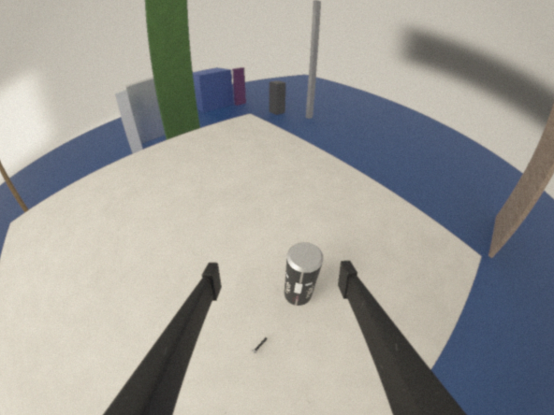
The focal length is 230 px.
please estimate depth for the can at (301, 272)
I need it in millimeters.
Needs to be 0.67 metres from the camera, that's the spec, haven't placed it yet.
It's 298 mm away.
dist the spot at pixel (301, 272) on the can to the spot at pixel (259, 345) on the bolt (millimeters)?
Somewhere around 157 mm.
